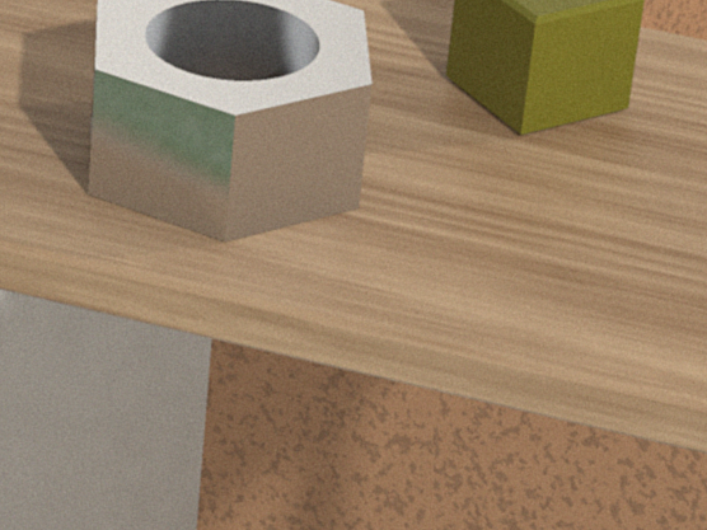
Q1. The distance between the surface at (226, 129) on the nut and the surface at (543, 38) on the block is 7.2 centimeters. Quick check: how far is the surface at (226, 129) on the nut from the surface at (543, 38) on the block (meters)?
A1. 0.072 m

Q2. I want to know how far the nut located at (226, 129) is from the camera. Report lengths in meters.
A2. 0.563 m

